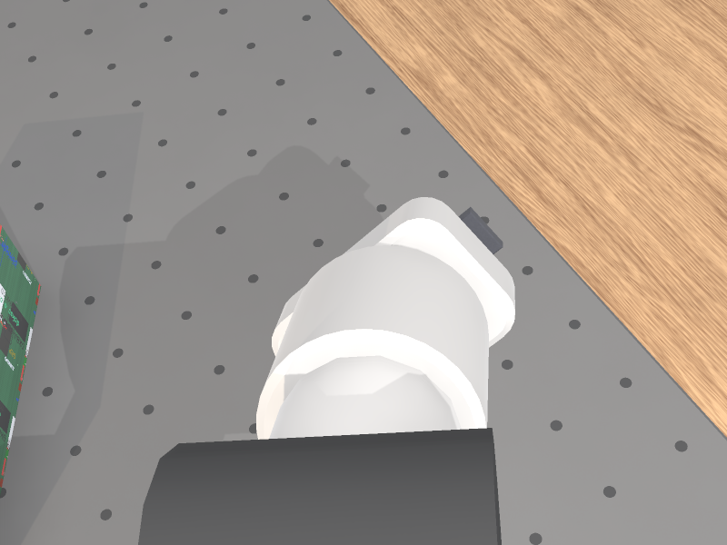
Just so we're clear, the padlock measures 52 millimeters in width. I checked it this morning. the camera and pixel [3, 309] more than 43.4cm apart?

yes

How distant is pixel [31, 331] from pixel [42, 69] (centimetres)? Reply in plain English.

The 3D distance between pixel [42, 69] and pixel [31, 331] comes to 20.6cm.

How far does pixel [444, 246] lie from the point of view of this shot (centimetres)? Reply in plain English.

The z-distance from the camera to pixel [444, 246] is 39.3cm.

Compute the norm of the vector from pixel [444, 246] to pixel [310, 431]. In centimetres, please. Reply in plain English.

Going straight from pixel [444, 246] to pixel [310, 431] covers 11.6cm.

